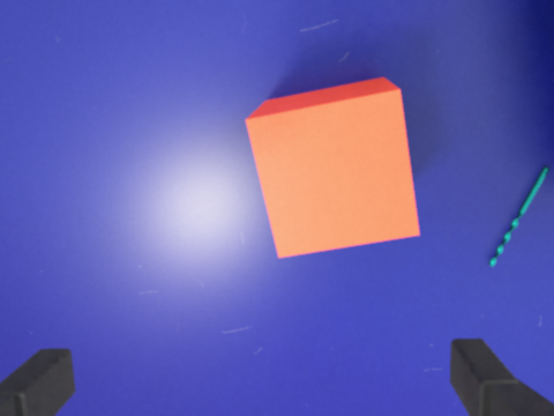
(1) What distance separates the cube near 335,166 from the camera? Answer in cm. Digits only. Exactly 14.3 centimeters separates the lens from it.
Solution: 14.3
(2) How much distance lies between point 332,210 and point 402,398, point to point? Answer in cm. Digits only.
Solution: 12.4
